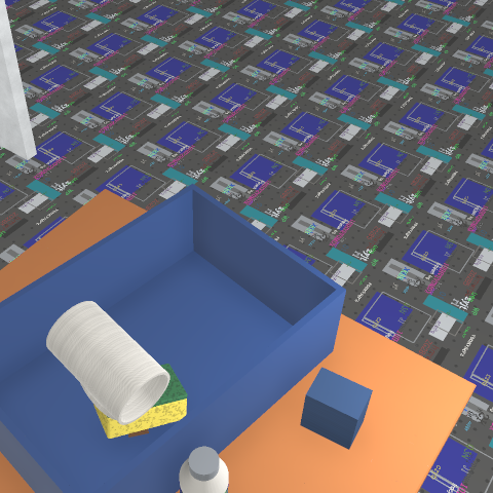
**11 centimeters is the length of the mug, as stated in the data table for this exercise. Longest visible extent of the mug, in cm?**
11 cm

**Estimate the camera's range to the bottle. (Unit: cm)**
58.2 cm

